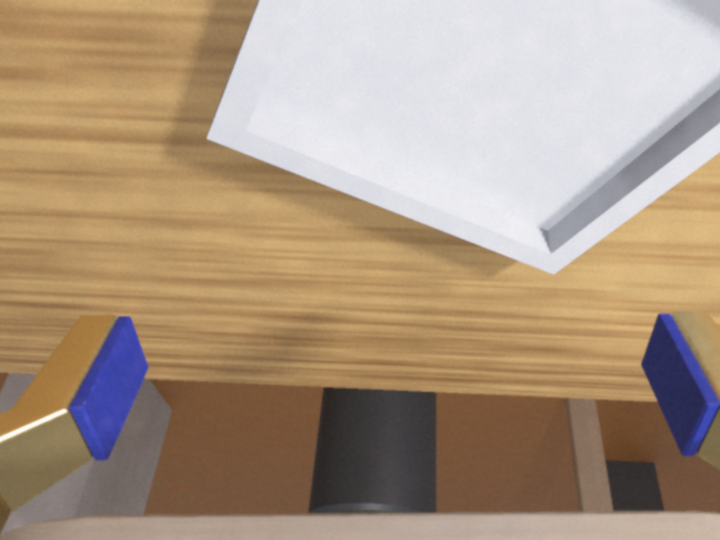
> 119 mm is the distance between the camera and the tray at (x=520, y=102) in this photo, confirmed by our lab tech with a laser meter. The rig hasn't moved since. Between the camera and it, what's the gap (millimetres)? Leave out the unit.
119
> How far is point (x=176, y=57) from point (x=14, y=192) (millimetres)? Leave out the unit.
67
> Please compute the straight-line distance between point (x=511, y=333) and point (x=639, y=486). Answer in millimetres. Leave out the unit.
2213
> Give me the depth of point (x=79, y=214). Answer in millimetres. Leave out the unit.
164
